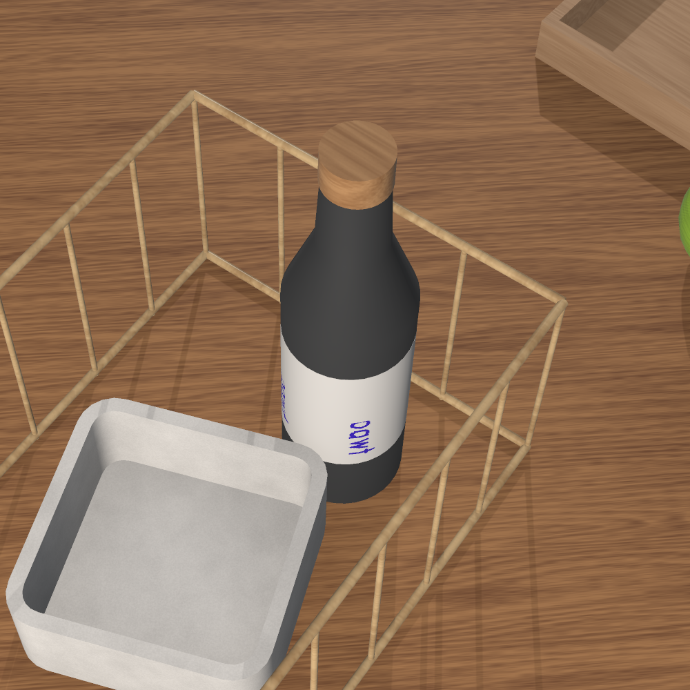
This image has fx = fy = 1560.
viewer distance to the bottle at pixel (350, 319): 64.1 centimeters
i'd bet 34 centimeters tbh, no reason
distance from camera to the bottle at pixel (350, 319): 64.1 centimeters
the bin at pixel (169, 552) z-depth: 74.6 centimeters
